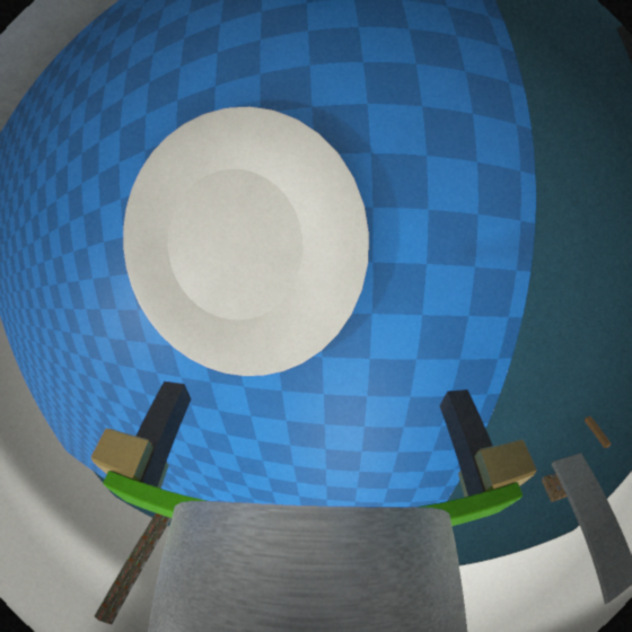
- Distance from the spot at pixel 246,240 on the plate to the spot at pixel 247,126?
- roughly 0.084 meters
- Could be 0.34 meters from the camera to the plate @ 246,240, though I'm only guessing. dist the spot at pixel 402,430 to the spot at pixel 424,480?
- roughly 0.102 meters
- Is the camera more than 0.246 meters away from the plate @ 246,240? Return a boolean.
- false
